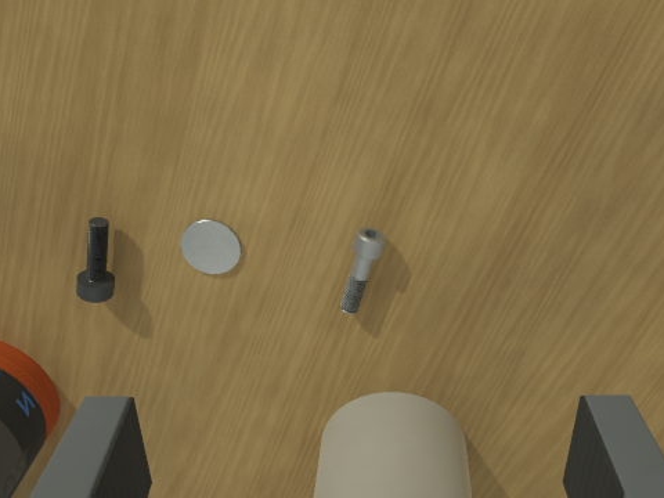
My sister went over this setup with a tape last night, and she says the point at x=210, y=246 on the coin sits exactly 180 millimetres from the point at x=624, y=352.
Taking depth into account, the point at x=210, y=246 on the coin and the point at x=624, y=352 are 180 millimetres apart.
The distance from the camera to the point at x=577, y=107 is 247 millimetres.
